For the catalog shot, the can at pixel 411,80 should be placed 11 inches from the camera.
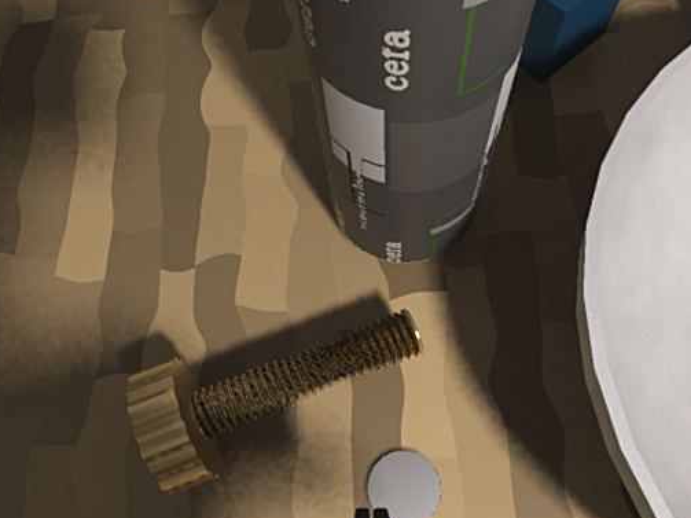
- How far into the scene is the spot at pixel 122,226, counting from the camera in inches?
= 9.4
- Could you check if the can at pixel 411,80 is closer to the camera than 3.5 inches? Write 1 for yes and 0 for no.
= 0
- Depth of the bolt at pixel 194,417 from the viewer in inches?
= 7.2
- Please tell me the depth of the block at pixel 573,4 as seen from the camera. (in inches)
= 8.6
